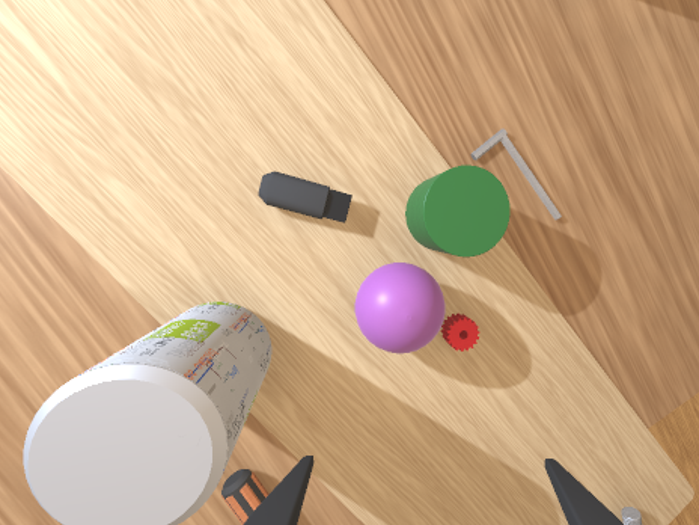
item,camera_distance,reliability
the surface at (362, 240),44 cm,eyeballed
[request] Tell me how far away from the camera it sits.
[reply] 26.8 cm.
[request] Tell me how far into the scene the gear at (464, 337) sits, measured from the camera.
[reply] 26.4 cm.
